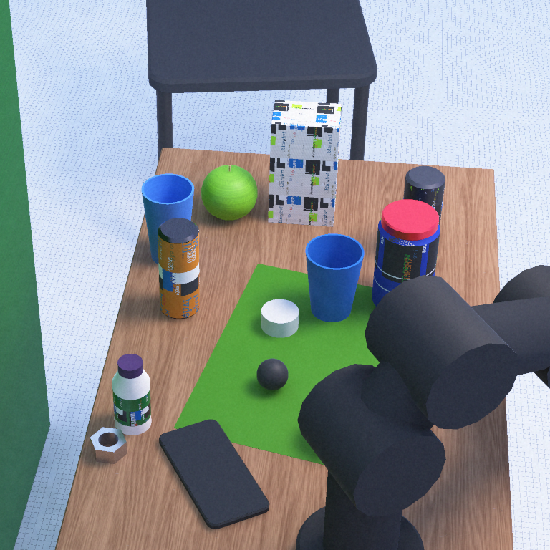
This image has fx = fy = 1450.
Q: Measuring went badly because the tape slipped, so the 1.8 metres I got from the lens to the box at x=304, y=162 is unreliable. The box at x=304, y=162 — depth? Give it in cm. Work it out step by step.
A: Actual span ≈ 17.8 cm
Opposite edges: (299, 223), (307, 101)
Span in the image = √((307 - 299)² + (223 - 101)²) = 122 px
Depth = focal length · actual span / span in the image = 1450 · 17.8 / 122 = 211.6 cm
